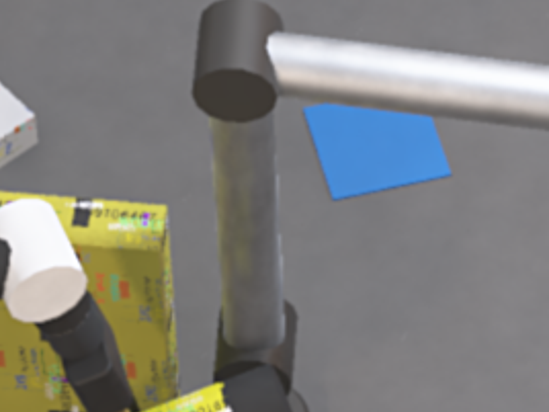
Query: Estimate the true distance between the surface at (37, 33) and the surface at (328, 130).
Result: 29 cm
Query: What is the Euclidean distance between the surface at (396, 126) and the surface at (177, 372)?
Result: Somewhere around 36 cm.
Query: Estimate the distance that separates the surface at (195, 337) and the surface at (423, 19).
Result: 41 cm
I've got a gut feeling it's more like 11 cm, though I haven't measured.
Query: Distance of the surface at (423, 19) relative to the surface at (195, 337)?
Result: Somewhere around 41 cm.
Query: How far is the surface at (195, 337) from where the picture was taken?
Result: Approximately 408 cm.
